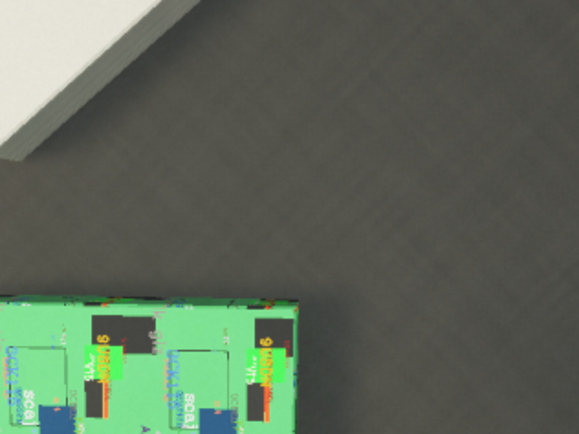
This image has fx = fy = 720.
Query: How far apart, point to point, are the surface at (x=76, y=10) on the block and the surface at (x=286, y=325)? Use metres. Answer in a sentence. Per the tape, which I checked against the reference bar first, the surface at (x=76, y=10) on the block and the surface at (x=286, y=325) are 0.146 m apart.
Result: No need to estimate: it's 0.146 m.
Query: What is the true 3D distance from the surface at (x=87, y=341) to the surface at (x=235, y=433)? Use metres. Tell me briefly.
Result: Straight line: 0.071 m.
